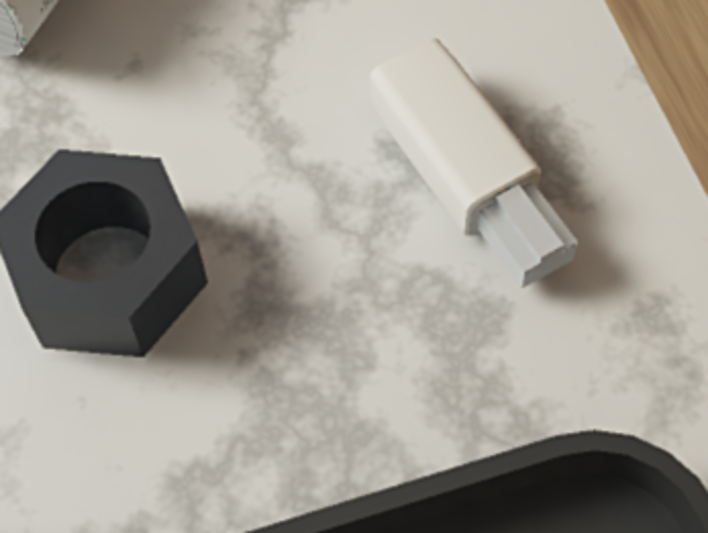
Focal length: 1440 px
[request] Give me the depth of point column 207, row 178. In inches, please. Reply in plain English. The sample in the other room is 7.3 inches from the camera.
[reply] 10.9 inches from the camera.
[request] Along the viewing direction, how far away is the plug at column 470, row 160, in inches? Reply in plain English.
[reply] Estimated at 10.3 inches.
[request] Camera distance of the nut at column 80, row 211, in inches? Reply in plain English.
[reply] Its depth is about 10.5 inches.
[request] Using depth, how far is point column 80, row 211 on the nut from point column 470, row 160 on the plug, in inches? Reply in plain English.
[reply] That's roughly 2.8 inches.
